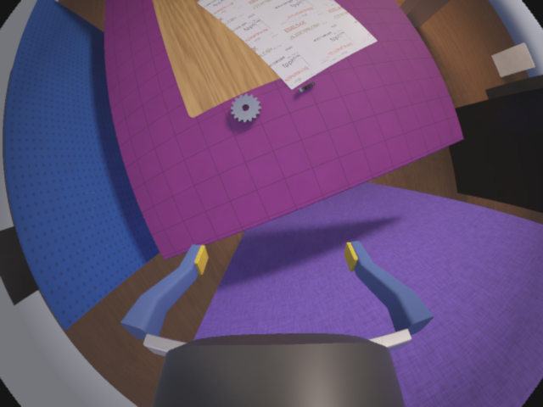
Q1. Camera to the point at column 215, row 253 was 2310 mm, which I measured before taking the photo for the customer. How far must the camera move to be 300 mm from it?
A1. 2010 mm

